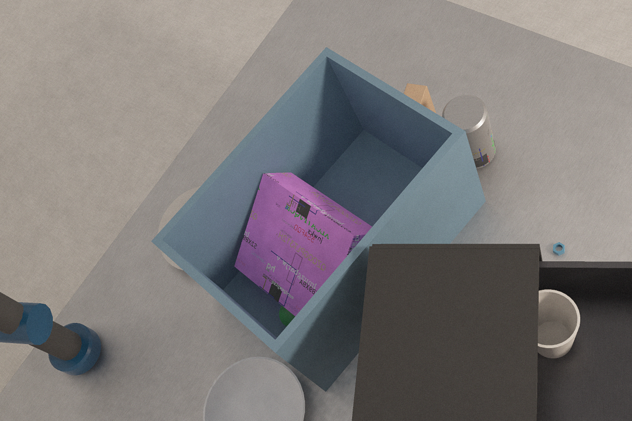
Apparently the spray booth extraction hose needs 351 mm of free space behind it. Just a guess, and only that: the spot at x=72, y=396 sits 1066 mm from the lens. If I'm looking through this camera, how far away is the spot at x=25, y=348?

approx. 2261 mm

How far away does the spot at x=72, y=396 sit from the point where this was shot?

approx. 1365 mm

